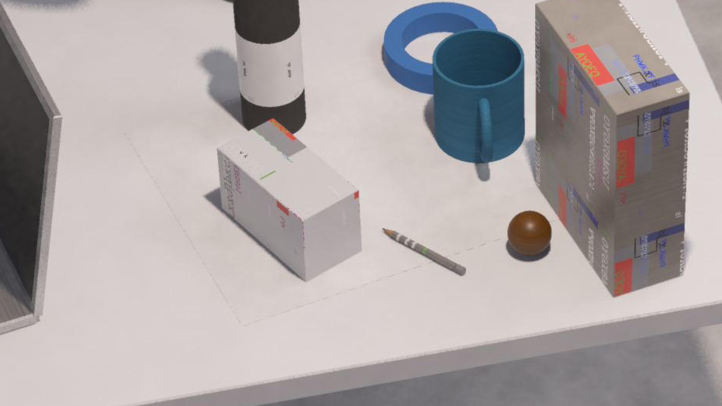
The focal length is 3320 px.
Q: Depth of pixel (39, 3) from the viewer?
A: 325 centimetres.
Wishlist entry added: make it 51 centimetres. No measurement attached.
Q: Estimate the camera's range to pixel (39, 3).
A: 325 centimetres.
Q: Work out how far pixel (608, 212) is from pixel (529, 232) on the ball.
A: 10 centimetres.
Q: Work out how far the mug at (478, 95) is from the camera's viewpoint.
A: 299 centimetres.
